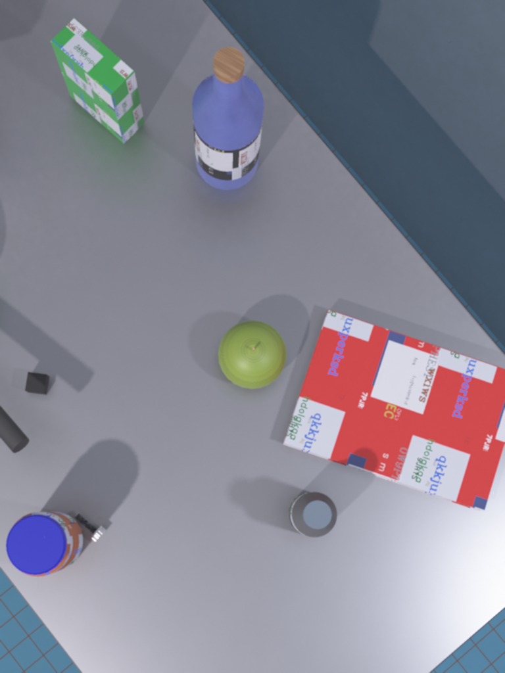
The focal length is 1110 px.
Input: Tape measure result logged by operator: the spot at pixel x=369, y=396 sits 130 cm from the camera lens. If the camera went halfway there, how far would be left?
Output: 65 cm
